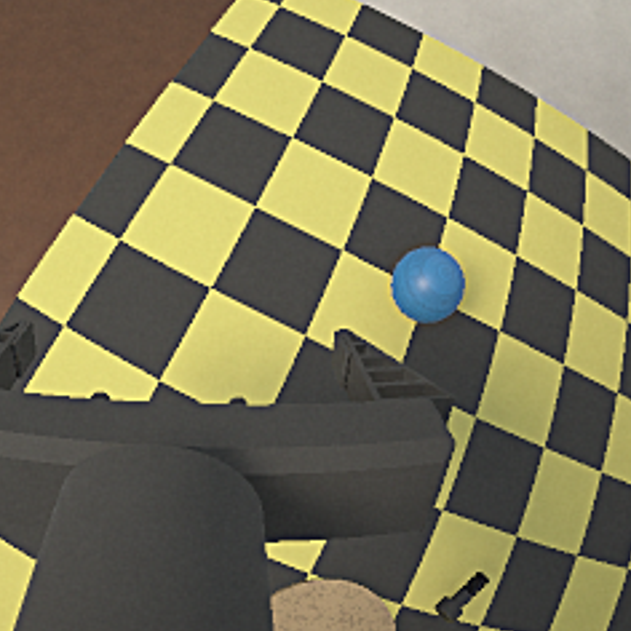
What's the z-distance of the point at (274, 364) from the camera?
about 28.3 cm
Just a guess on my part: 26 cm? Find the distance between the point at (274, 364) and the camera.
about 28.3 cm
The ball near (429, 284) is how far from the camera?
about 27.7 cm
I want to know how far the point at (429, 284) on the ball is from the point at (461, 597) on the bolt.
about 17.8 cm
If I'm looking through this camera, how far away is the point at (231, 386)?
about 27.3 cm
